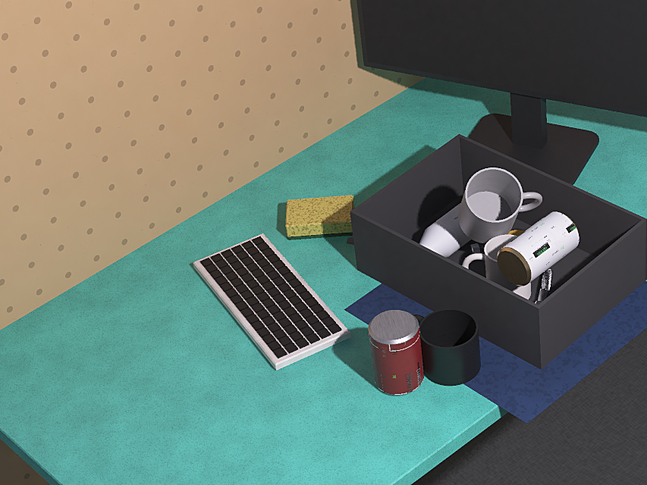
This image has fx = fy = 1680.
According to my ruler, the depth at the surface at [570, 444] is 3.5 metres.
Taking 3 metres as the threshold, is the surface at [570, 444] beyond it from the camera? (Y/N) Y.
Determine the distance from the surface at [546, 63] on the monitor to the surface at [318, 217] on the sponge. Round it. I get 0.5 metres.
